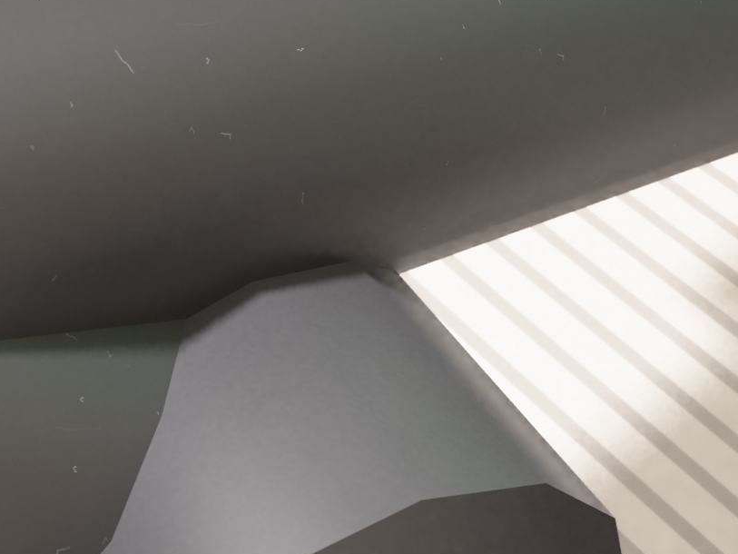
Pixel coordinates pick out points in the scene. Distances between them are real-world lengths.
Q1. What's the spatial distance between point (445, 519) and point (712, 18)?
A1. Around 10.3 centimeters.

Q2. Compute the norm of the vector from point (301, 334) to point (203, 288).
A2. Around 1.2 centimeters.

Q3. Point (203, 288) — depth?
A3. Around 16.3 centimeters.

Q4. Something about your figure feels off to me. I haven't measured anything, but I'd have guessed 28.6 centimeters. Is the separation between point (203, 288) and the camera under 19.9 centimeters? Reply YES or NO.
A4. YES.

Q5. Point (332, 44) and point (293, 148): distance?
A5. Around 1.3 centimeters.

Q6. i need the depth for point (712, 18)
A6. Around 21.8 centimeters.

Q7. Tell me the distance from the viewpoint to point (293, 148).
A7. Around 16.3 centimeters.

